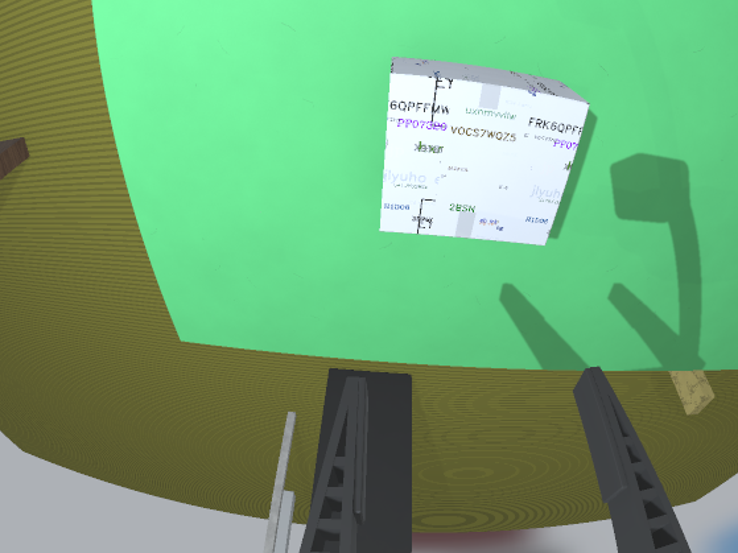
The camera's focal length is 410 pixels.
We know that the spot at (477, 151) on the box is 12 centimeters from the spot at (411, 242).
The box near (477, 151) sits 21.6 centimeters from the camera.
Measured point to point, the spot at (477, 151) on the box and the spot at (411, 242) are 12 centimeters apart.
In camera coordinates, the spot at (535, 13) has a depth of 20.2 centimeters.
